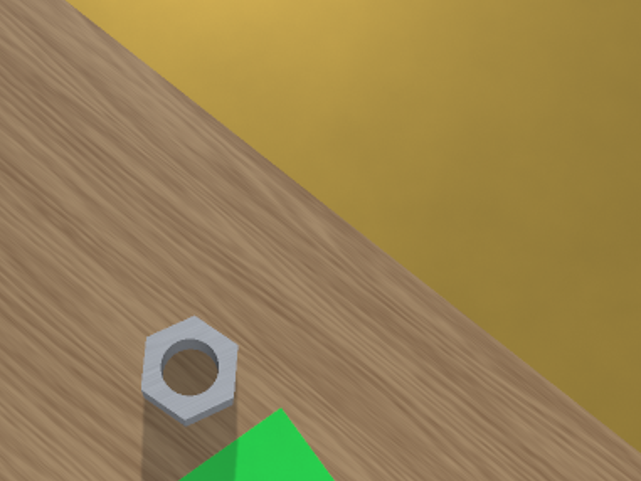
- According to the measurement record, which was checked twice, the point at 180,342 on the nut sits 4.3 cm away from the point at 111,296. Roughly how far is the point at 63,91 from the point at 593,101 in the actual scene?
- About 25.2 cm.
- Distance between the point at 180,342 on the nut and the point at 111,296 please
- 4.3 cm.
